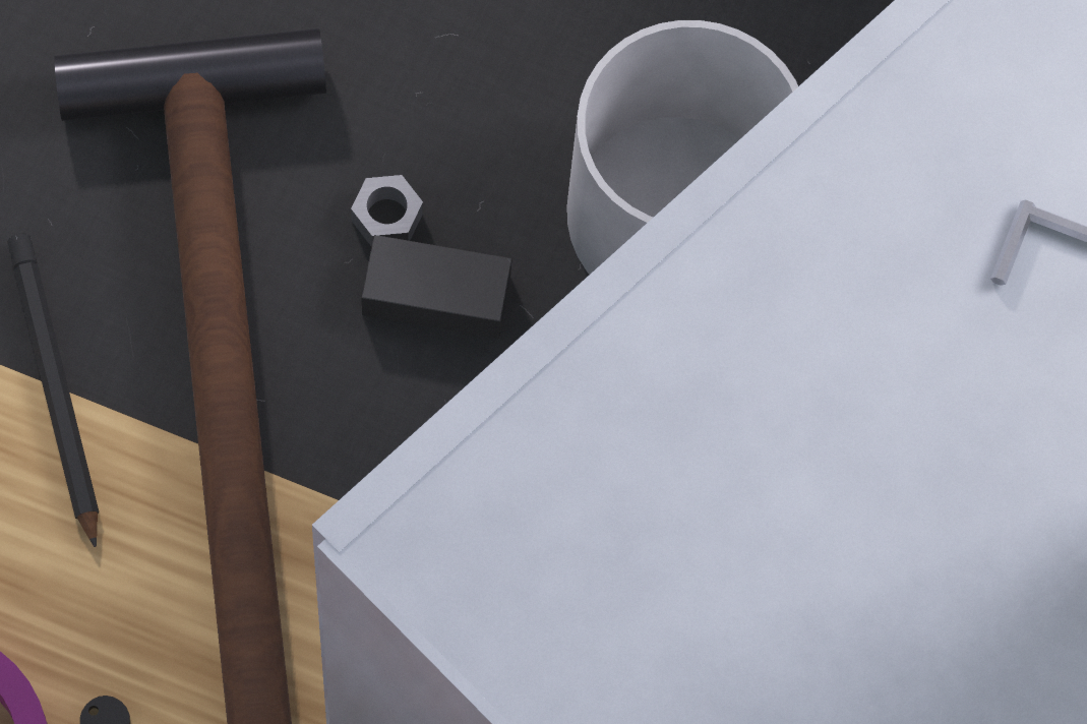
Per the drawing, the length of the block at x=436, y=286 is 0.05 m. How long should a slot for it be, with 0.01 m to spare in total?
0.06 m
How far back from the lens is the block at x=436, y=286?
1.29 m
